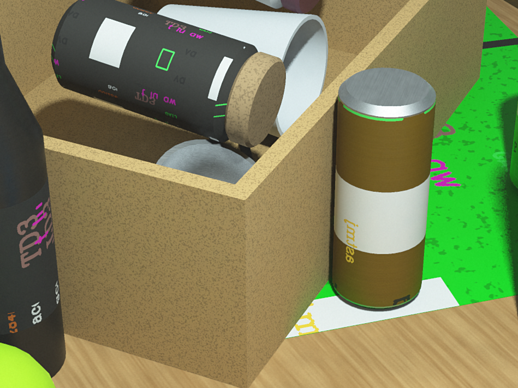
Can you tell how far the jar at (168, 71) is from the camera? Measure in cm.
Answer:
Approximately 77.5 centimeters
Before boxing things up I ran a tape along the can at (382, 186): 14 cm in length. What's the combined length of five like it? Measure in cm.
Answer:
70 centimeters
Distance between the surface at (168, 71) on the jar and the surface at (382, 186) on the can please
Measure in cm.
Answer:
Approximately 14.9 centimeters
